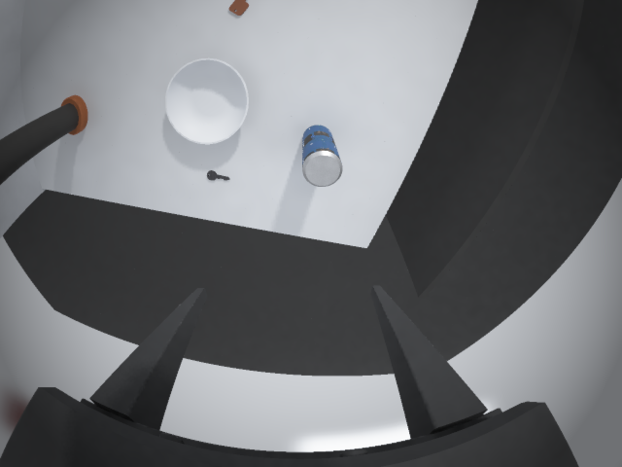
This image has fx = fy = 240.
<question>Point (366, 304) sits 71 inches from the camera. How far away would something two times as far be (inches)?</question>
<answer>142</answer>
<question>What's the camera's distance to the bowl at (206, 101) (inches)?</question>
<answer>10.2</answer>
